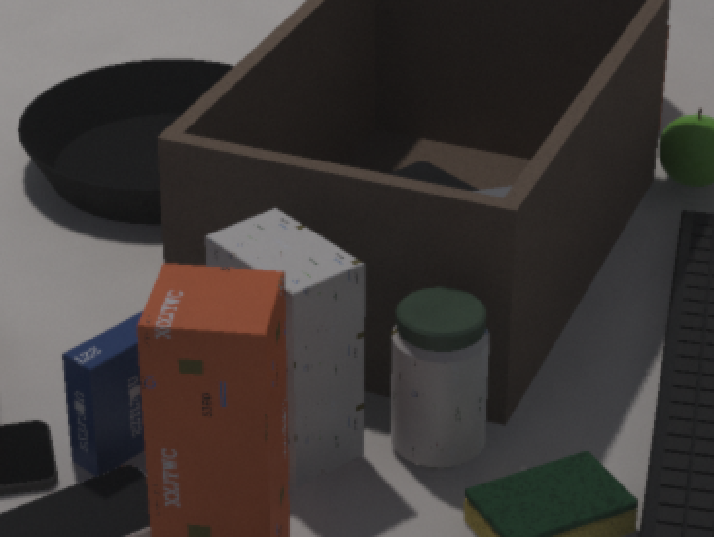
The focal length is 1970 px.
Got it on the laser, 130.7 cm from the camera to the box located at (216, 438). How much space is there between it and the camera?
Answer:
130.7 cm.
